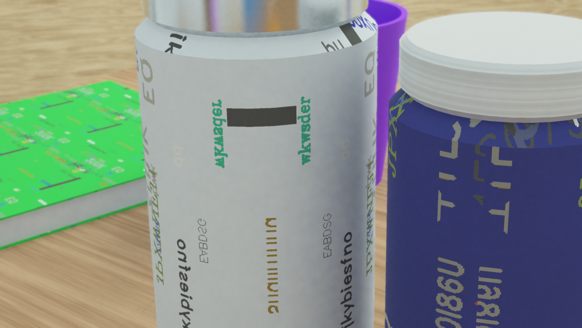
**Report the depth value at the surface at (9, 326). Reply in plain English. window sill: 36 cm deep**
It's about 39.9 cm away.

